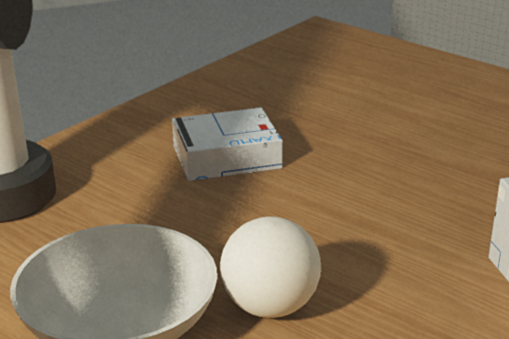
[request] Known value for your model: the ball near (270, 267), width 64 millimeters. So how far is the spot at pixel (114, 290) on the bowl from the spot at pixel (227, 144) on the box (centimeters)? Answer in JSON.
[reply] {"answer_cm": 18.5}
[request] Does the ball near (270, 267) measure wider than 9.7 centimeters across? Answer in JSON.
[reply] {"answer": false}
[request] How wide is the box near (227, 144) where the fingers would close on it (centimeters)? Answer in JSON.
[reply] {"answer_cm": 9}
